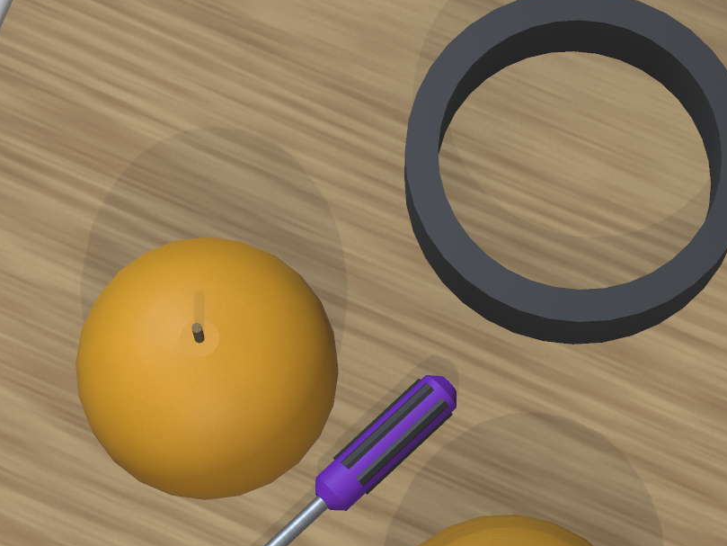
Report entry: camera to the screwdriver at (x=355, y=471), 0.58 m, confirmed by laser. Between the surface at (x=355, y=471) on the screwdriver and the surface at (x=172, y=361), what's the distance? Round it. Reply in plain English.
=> I get 0.06 m.
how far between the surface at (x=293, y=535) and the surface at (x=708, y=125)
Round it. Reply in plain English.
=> I get 0.14 m.
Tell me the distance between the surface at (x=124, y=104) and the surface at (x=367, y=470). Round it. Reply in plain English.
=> I get 0.11 m.
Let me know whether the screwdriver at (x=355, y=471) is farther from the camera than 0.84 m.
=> nope
